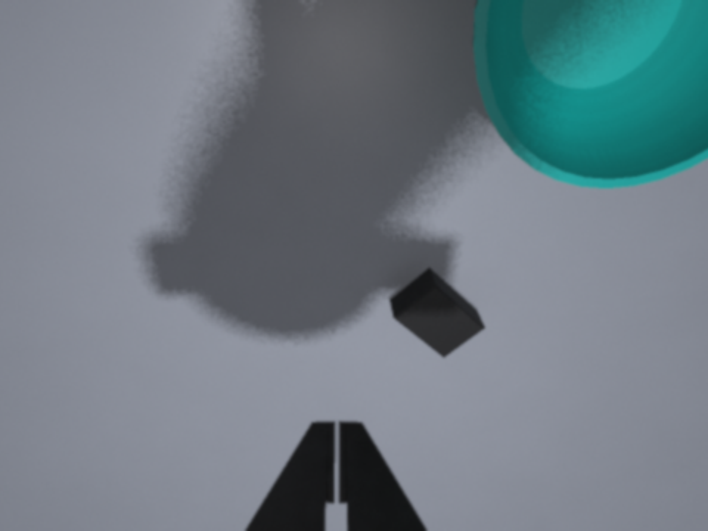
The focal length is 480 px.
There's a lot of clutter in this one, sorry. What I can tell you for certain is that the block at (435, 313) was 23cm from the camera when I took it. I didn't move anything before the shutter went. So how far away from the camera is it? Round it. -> It's 23cm away.
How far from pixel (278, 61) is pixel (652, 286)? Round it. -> I get 21cm.
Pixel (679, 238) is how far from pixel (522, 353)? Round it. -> It comes to 10cm.
